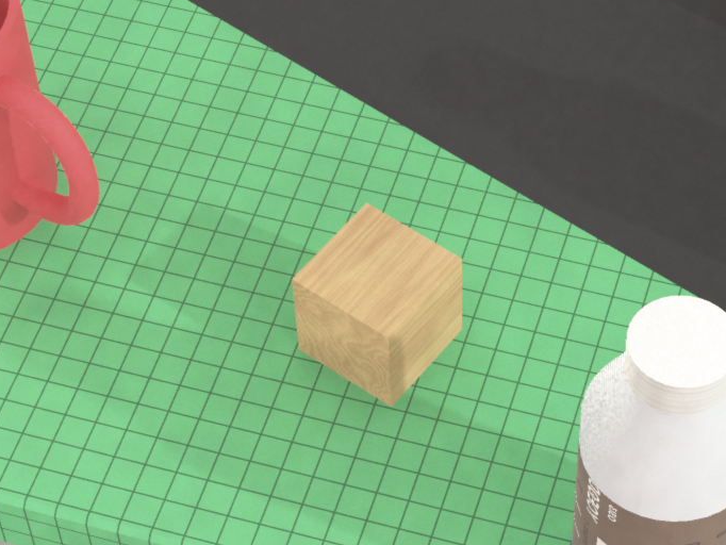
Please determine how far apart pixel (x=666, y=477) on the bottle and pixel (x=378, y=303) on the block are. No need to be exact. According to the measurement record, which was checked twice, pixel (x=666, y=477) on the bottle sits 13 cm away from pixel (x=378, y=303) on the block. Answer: 13 cm
